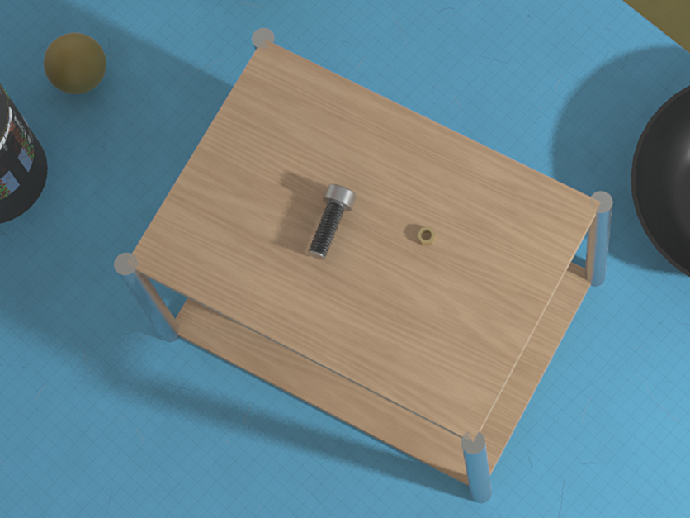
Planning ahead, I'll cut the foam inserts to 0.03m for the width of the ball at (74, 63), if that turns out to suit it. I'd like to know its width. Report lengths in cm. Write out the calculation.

Distance from the camera ≈ 140.1 cm
Opposite edges: (44, 63), (106, 63)
Size in the image = 106 - 44 = 62 px
Focal length ≈ 2030 px
Actual size = distance from the camera · size in the image / focal length = 140.1 · 62 / 2030 = 4.3 cm
